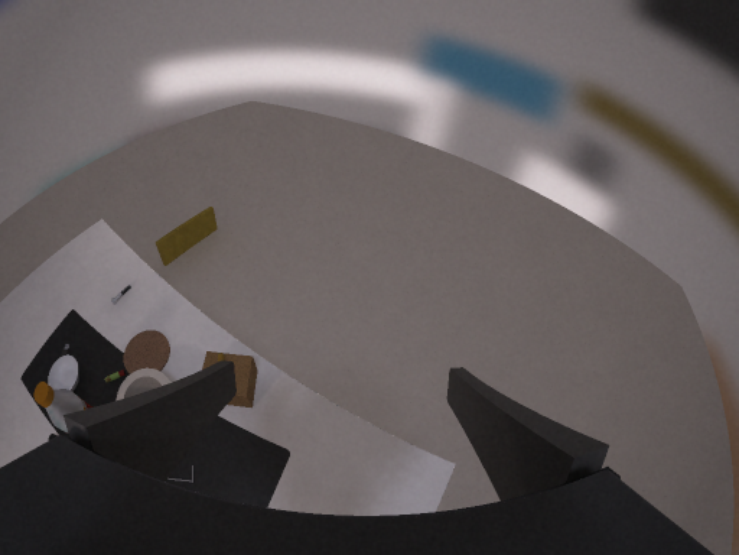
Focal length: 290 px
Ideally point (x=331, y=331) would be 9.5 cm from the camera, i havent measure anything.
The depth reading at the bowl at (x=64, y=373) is 31.6 cm.
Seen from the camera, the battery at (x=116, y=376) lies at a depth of 35.3 cm.
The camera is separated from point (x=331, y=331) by 159.9 cm.
